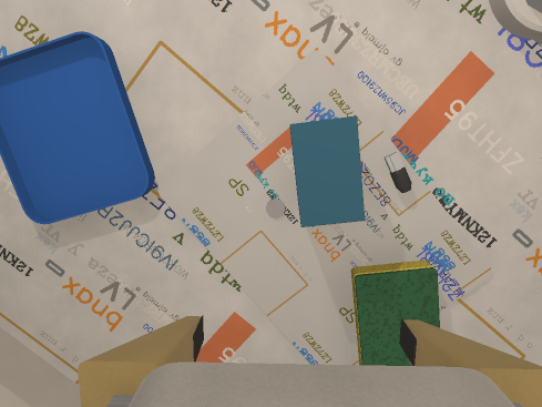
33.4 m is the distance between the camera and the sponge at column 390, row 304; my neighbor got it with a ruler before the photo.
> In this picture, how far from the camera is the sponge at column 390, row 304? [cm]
About 33.4 cm, going by the photo. Is 33.4 m a typo?
